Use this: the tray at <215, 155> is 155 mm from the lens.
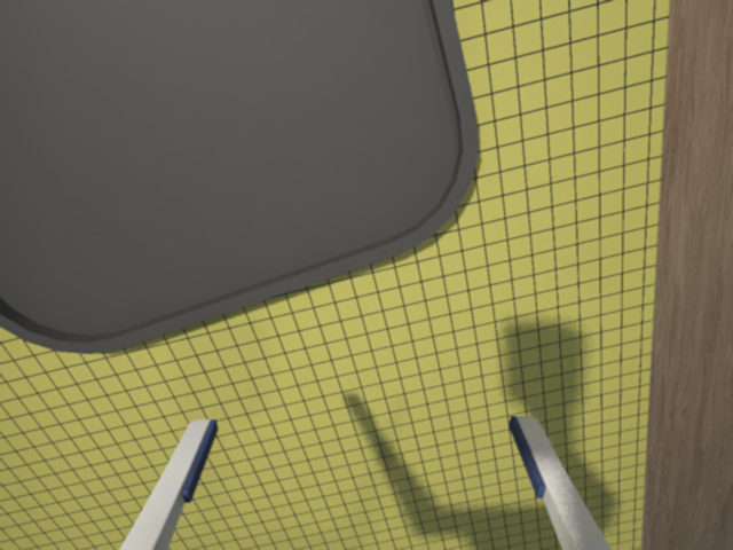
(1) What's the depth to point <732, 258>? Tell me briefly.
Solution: The depth of point <732, 258> is 1022 mm.
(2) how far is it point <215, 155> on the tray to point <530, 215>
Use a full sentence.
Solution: Measured in 3D, the distance from point <215, 155> on the tray to point <530, 215> is 123 mm.
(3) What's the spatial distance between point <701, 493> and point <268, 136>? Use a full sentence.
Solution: Measured in 3D, the distance from point <701, 493> to point <268, 136> is 1804 mm.
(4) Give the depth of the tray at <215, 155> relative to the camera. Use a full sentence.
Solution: Relative to the camera, the tray at <215, 155> sits at a depth of 155 mm.
